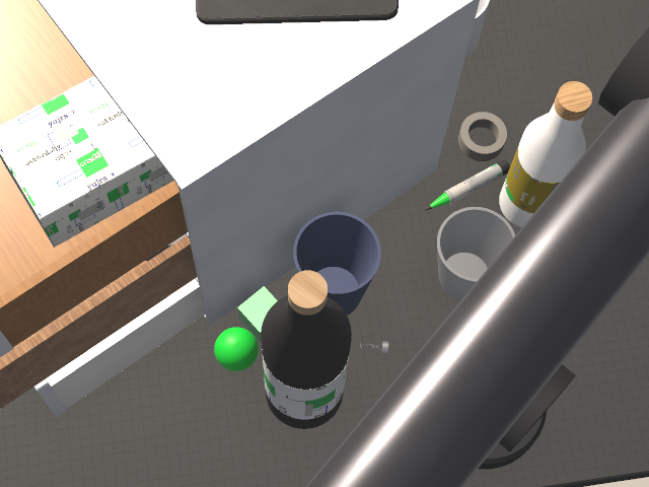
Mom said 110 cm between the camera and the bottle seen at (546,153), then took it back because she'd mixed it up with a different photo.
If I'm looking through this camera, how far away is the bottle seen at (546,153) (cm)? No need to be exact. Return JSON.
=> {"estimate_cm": 113}
